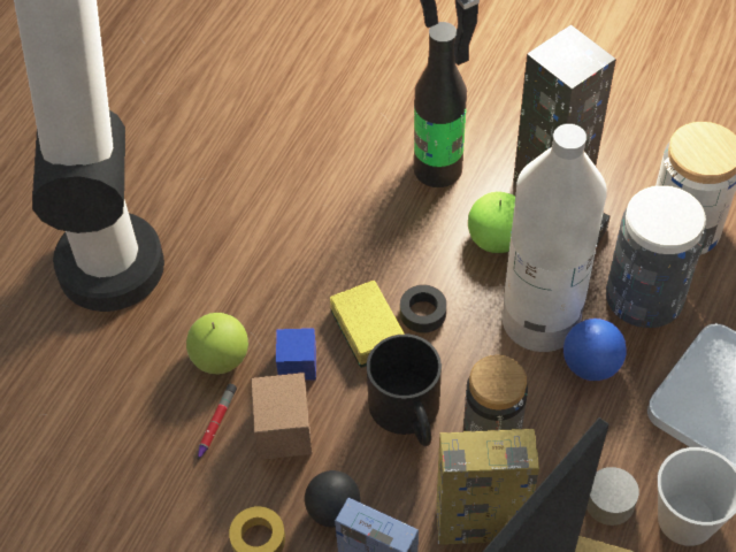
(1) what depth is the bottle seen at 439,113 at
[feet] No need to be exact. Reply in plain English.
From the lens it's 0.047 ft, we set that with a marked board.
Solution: Roughly 5 ft. The 0.047 ft figure must have the wrong number or unit.
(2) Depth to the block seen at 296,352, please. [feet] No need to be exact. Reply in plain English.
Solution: The depth is 5 ft.
